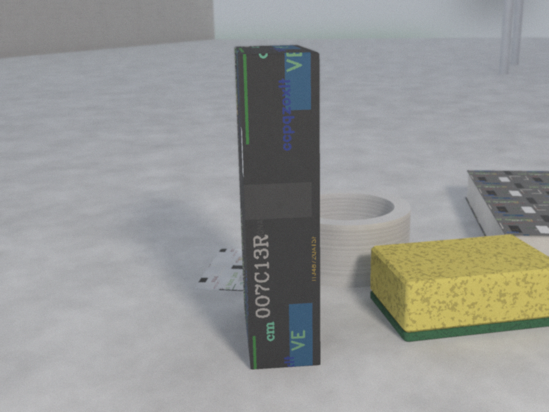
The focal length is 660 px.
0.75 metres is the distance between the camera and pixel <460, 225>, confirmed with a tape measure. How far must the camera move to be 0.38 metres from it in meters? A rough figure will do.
0.37 metres
